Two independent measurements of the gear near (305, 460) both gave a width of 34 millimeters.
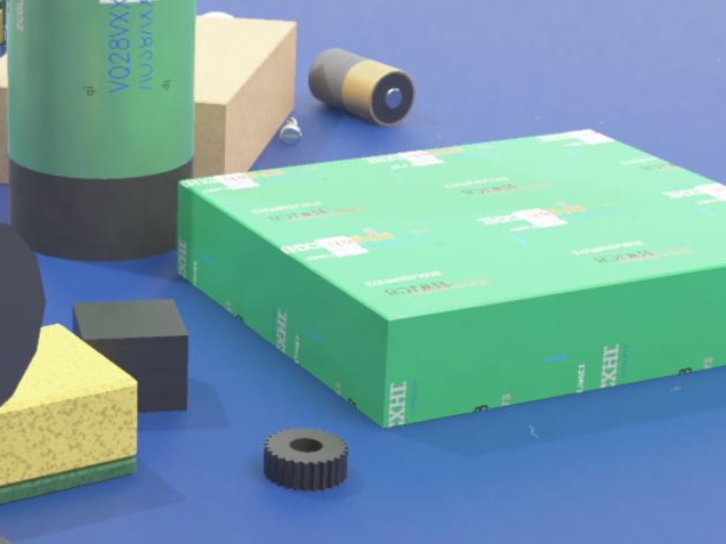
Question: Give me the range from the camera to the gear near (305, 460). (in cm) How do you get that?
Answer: Actual size ~ 3.4 cm (your figure)
Edge pixels: (264, 459), (347, 459)
Size in the image = 347 - 264 = 83 px
Focal length ~ 1930 px
Distance from the camera = focal length * actual size / size in the image = 1930 * 3.4 / 83 = 79.1 cm
